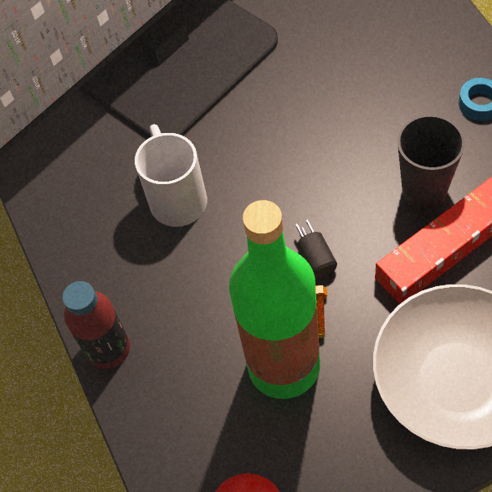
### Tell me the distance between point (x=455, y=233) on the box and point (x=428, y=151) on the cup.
Around 0.106m.

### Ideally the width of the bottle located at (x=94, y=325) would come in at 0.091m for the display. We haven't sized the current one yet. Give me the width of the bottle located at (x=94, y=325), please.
Around 0.045m.

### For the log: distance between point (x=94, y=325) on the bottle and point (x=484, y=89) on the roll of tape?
Around 0.551m.

